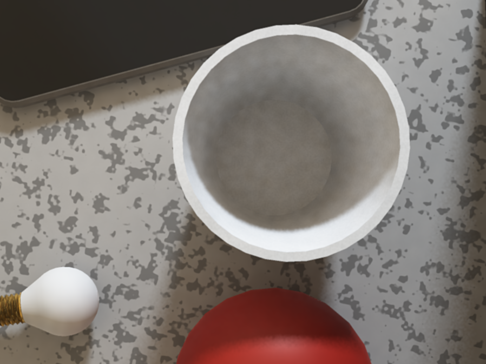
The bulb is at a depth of 31.7 cm.
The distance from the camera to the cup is 33.9 cm.
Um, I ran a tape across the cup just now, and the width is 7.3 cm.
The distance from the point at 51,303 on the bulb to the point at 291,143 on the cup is 11.1 cm.
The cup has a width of 7.3 cm.
